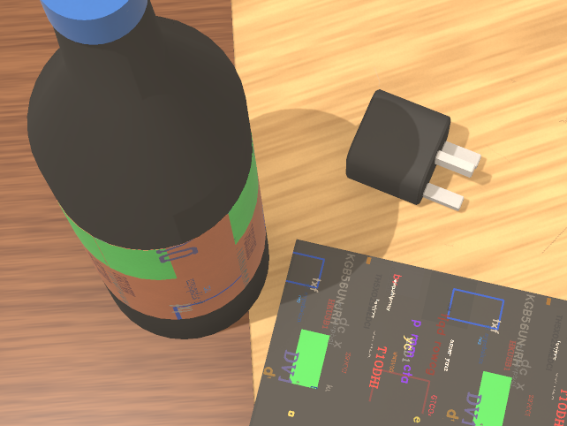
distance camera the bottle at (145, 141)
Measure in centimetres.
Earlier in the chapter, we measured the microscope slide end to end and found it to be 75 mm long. 50.6 cm
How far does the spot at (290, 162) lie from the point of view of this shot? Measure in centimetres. 73.8 cm
